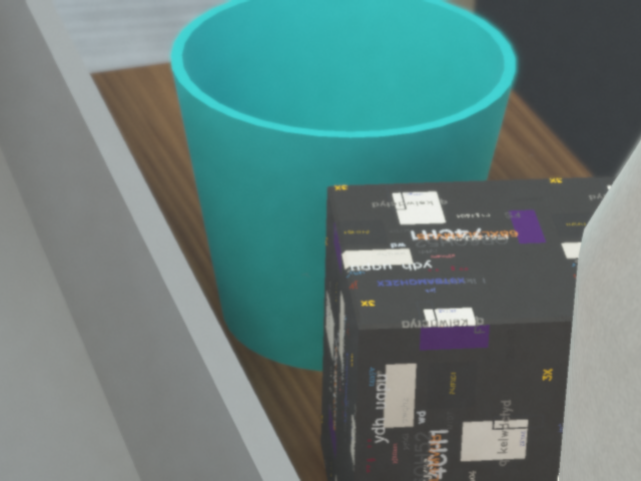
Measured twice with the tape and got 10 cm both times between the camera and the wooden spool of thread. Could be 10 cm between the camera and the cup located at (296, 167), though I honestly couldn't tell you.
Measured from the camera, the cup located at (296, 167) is 57.4 cm away.
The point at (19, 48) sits 65.3 cm from the camera.
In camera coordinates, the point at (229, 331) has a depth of 63.2 cm.
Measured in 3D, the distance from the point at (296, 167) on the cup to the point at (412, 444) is 9 cm.
